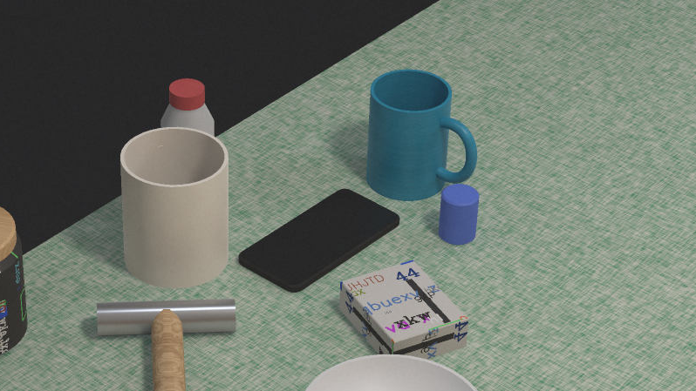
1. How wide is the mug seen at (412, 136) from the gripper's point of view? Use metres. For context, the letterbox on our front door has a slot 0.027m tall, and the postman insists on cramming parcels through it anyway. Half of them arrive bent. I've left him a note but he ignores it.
0.09
